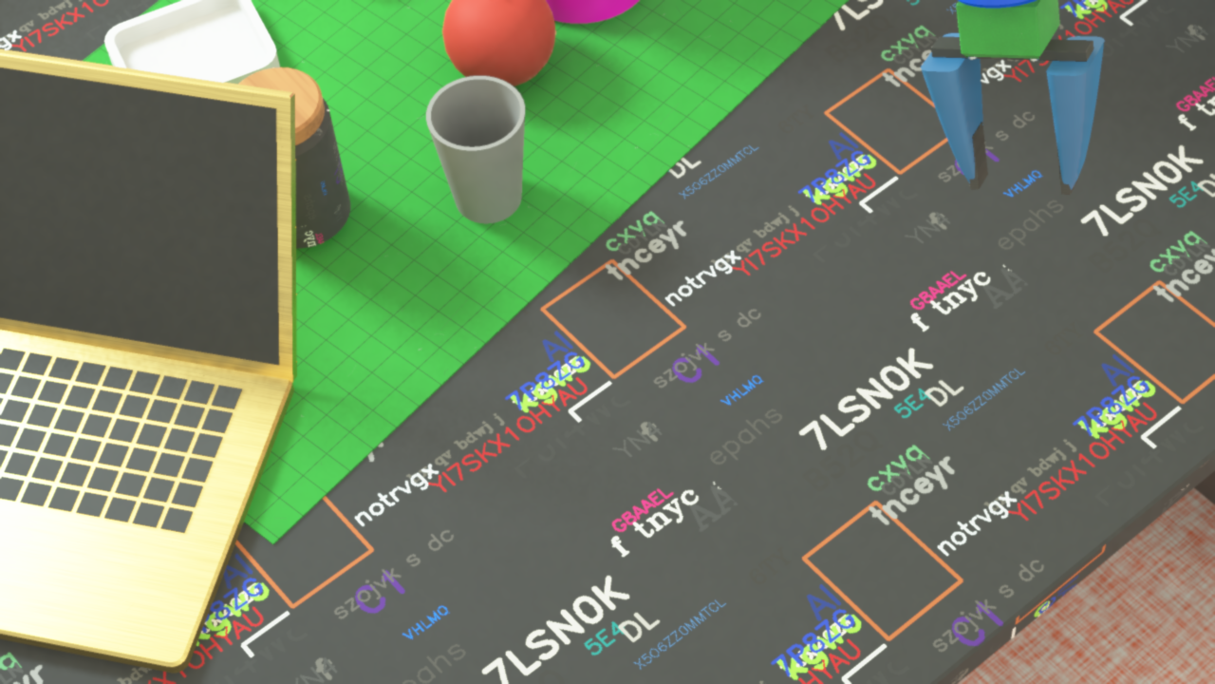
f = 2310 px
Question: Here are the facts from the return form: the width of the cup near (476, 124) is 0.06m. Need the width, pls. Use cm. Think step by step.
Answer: Physical span = 6.0 cm (given)
No estimate is needed, so the answer is 6.0 cm.
